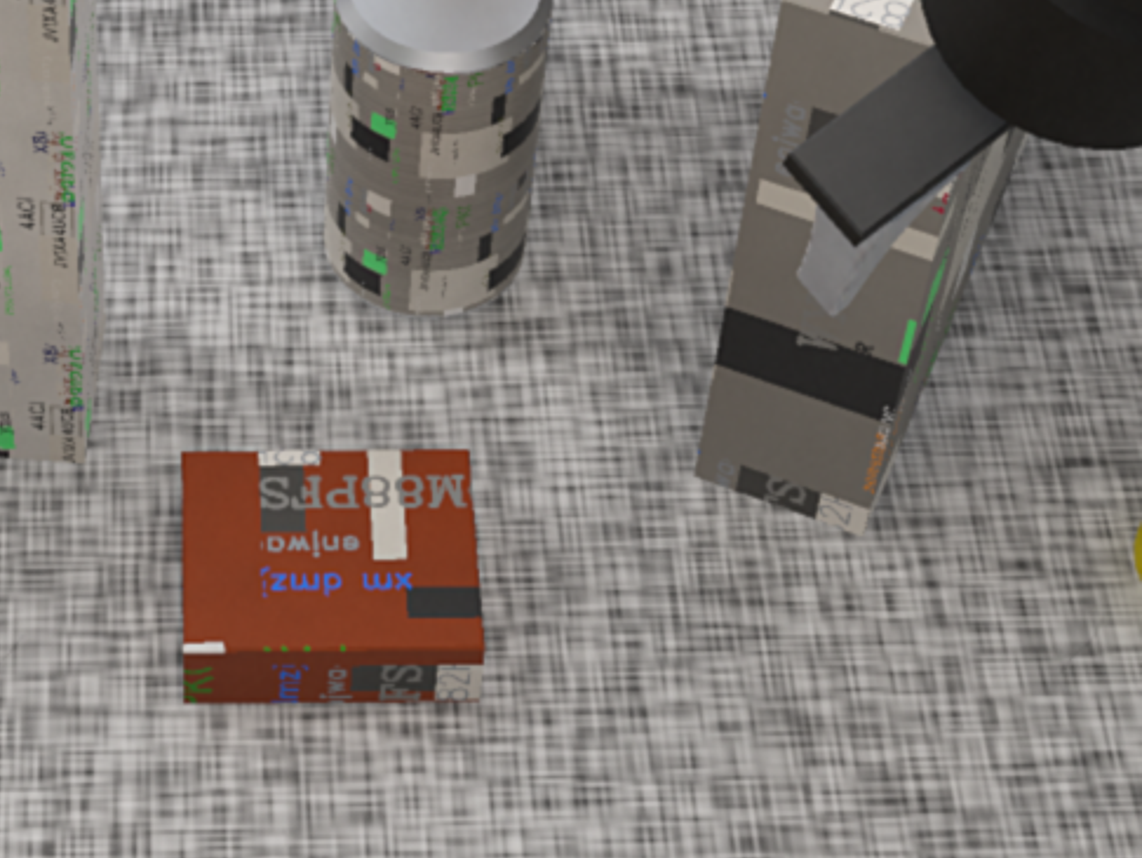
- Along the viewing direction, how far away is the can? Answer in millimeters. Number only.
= 1029
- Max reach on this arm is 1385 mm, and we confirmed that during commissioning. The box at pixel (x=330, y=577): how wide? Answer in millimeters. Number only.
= 86
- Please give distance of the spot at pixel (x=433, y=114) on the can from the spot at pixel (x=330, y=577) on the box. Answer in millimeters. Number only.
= 142
